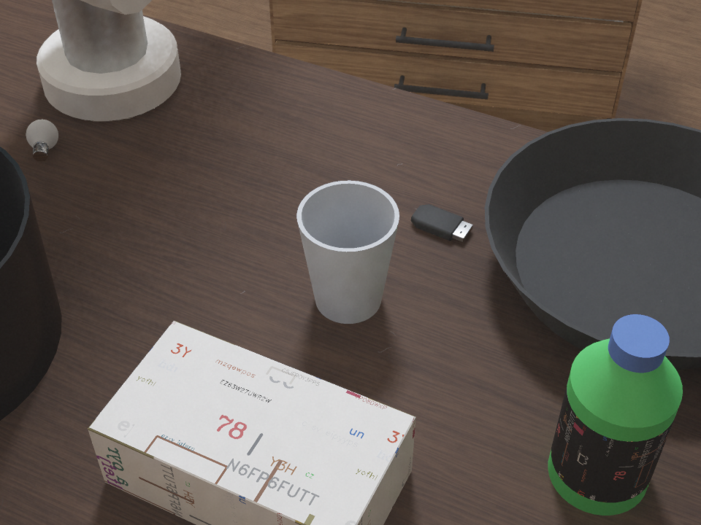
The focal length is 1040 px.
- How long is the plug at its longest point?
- 1.8 in
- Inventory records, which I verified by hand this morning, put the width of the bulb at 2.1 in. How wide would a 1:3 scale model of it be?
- 0.7 in
